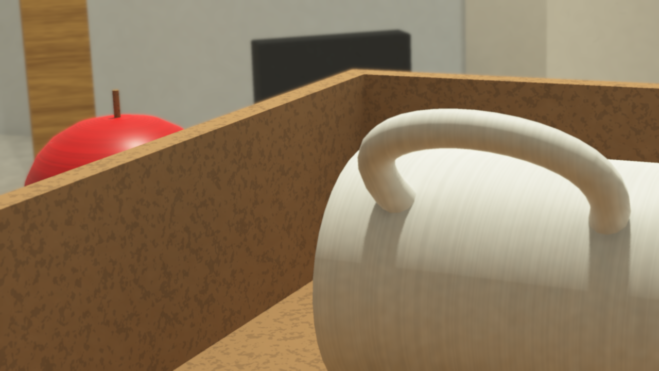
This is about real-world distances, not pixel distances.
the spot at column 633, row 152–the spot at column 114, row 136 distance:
19 cm
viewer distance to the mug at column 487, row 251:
32.7 cm
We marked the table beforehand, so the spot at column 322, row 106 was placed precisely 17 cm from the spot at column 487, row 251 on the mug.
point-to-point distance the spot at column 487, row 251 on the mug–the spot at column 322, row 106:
17 cm
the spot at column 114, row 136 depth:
45.9 cm
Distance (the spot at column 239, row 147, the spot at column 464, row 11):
339.8 cm
